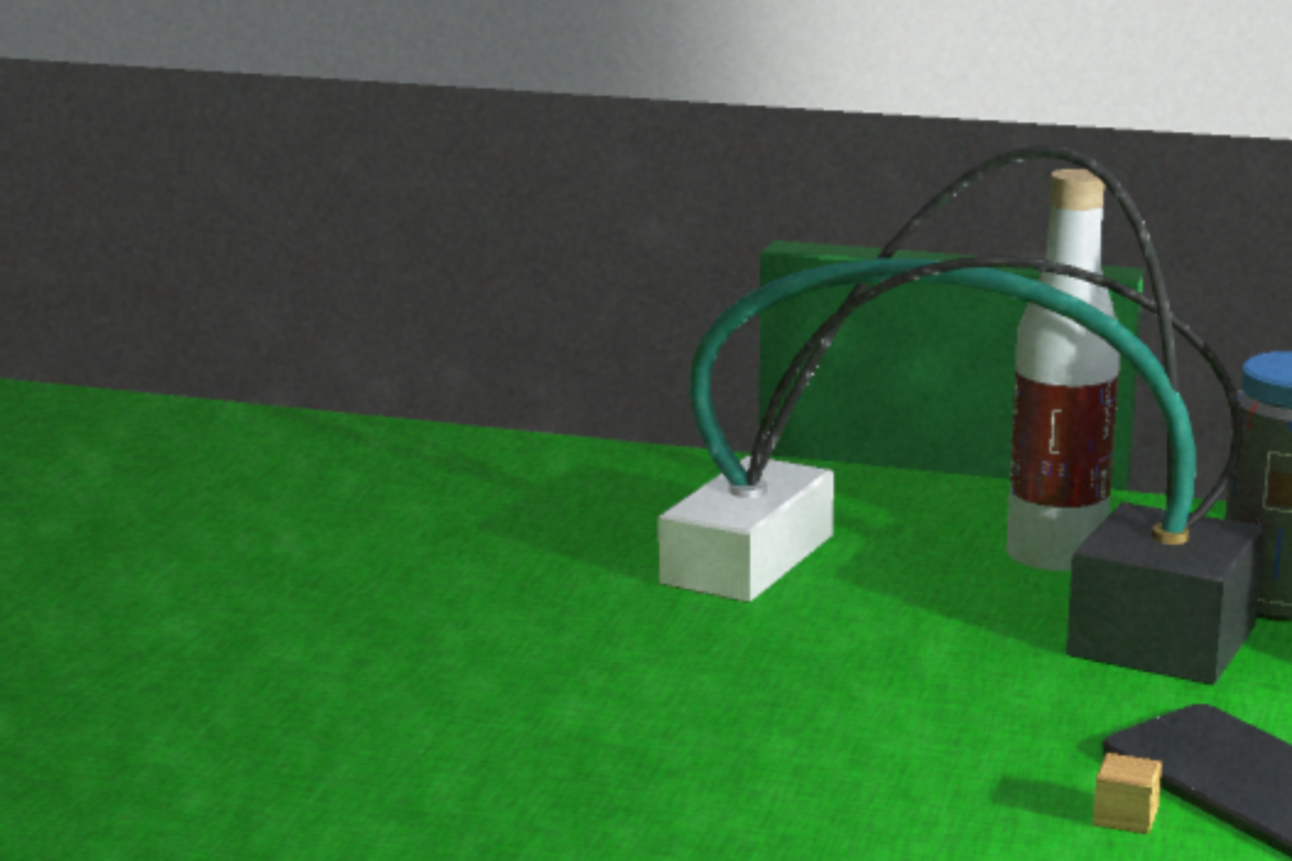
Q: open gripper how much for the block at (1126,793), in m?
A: 0.028
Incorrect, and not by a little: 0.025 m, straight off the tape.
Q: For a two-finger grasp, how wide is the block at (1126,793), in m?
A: 0.025
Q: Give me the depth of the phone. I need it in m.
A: 0.964
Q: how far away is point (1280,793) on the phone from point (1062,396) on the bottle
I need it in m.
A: 0.281
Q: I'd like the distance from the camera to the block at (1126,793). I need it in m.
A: 0.94
